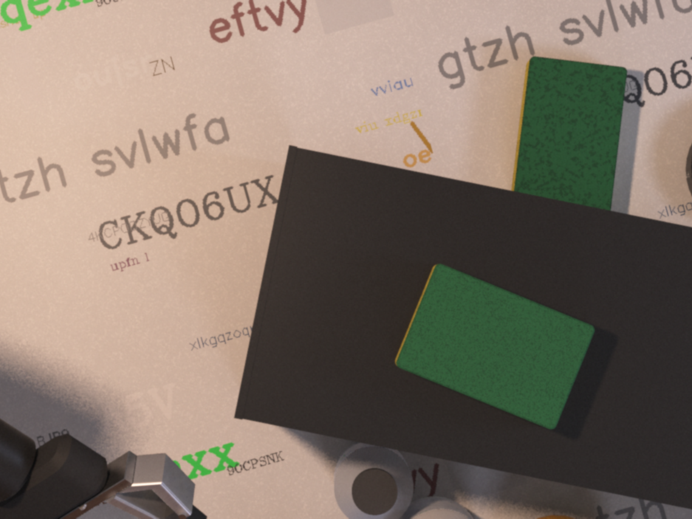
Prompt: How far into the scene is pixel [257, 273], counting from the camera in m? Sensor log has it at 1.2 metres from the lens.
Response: According to the information above, 1.2 metres.

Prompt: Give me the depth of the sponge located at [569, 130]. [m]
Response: It's 1.18 metres away.

